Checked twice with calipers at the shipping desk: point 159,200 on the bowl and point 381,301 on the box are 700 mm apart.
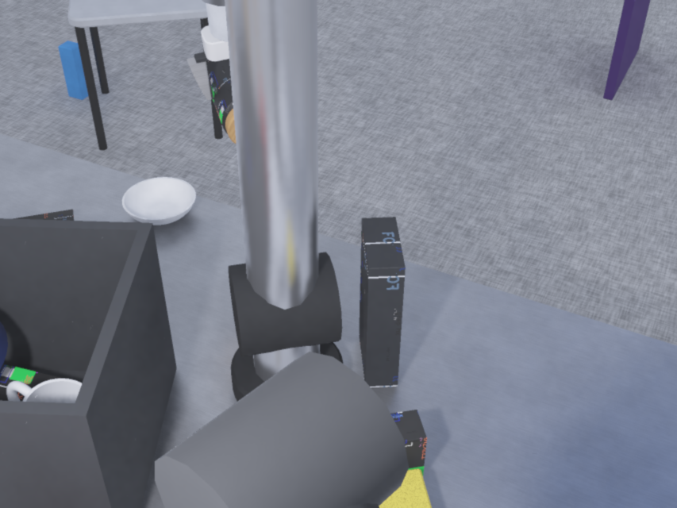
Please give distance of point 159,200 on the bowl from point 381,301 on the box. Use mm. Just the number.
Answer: 700
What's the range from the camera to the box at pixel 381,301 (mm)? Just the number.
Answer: 1316
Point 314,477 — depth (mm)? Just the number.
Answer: 486
